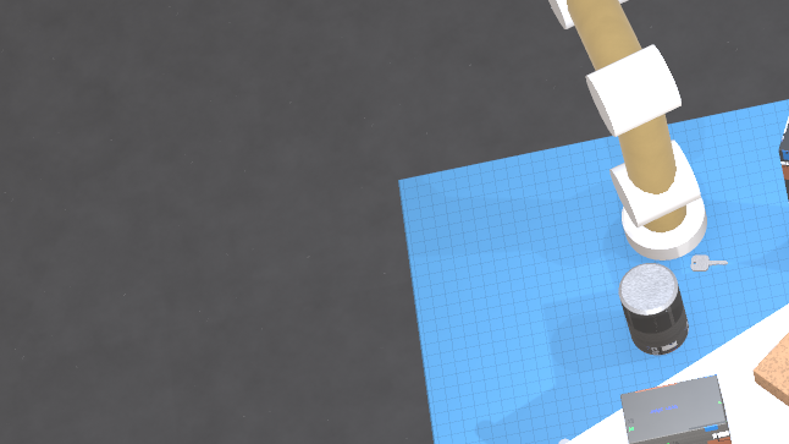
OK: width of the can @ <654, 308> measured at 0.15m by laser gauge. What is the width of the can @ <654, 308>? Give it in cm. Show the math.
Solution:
True span = 15.0 cm, as given
Answer: 15.0 cm
